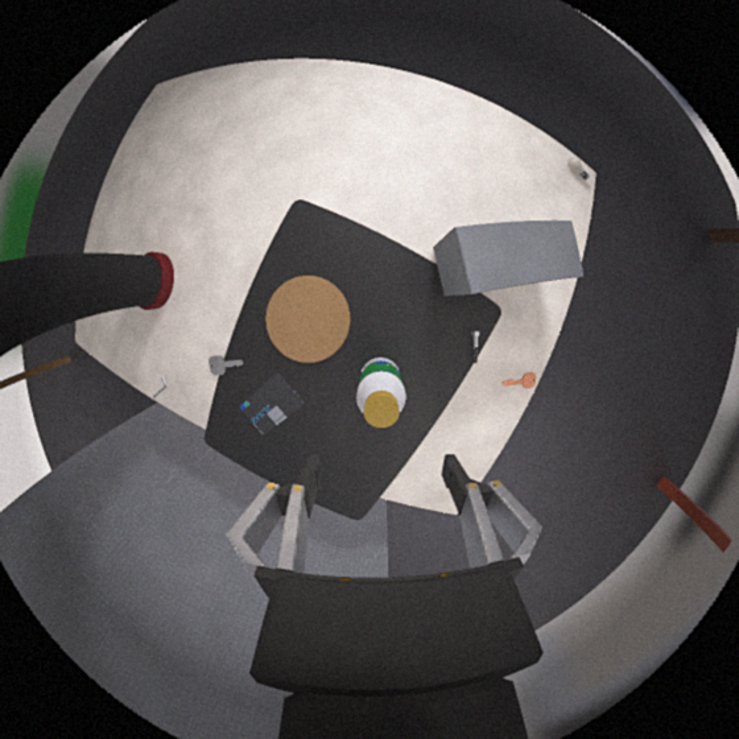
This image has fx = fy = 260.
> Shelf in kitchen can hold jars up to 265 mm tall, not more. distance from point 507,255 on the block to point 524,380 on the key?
191 mm
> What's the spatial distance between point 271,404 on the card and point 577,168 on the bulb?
571 mm
